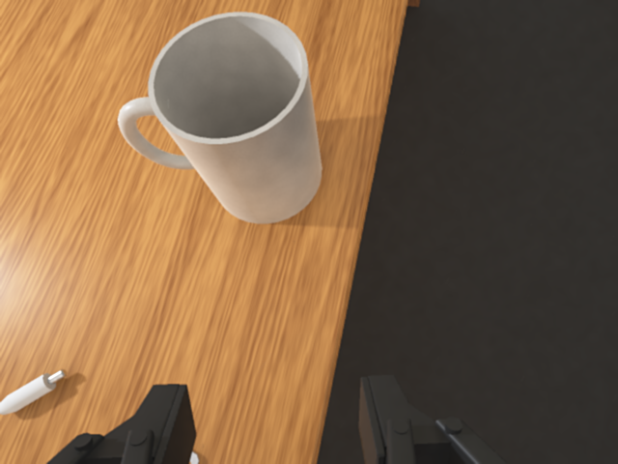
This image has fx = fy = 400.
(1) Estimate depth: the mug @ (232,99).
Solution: 278 mm.
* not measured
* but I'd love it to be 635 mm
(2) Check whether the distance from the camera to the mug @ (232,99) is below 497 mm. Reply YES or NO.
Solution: YES.
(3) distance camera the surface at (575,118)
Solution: 1135 mm.
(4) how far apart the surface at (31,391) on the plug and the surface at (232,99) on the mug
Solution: 231 mm.
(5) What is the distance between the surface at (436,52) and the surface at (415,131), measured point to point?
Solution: 300 mm.
